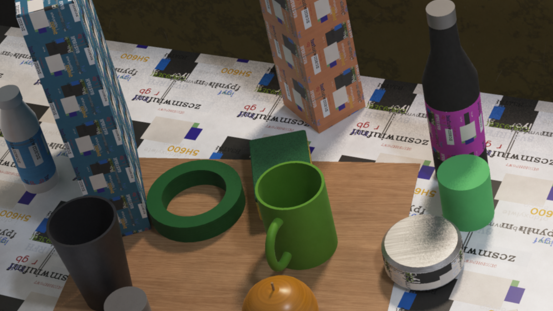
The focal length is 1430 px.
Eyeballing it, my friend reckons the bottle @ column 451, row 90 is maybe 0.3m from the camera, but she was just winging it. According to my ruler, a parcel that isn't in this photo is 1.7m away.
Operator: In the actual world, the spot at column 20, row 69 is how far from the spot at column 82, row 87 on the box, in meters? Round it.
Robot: 0.5
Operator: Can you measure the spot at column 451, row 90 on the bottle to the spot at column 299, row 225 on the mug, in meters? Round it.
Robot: 0.2
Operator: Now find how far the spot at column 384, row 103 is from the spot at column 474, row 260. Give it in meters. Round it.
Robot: 0.3
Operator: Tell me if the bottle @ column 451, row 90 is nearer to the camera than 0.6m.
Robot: no
